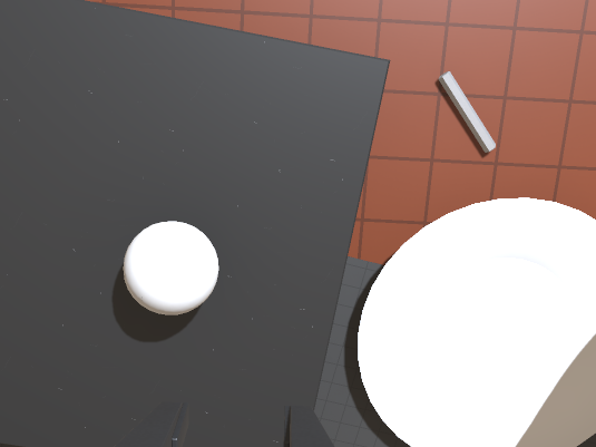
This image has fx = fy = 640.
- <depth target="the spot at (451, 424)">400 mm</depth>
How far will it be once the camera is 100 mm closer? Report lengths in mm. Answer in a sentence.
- It works out to 300 mm.
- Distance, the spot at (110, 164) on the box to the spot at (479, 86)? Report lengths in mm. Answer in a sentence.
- It comes to 207 mm.
